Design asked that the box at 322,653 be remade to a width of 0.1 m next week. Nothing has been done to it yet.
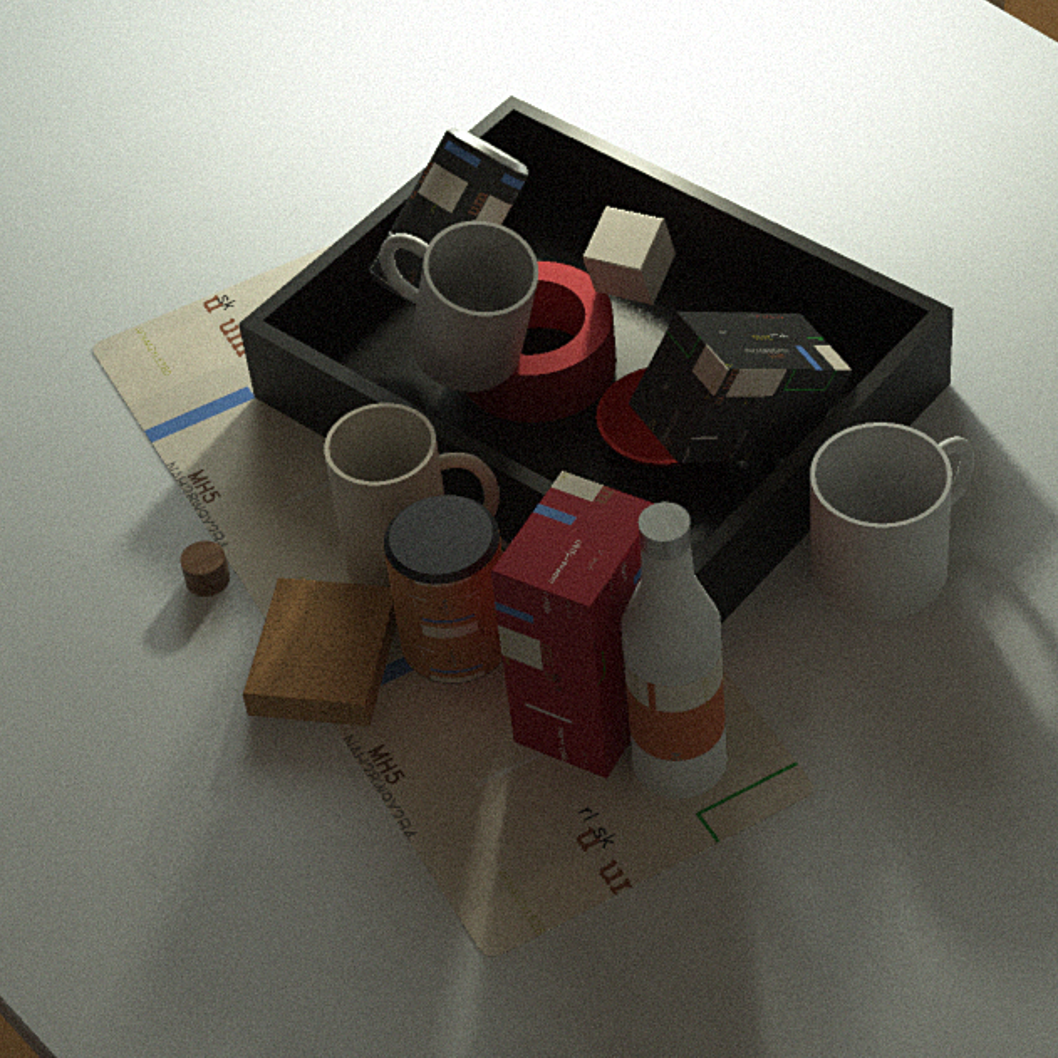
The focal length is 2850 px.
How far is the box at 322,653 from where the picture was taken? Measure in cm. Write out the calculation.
Real size ≈ 8.7 cm
Edges: (256, 645), (386, 657)
Apparent size = √((386 - 256)² + (657 - 645)²) = 131 px
Depth = focal length × real size / apparent size = 2850 × 8.7 / 131 = 189.3 cm
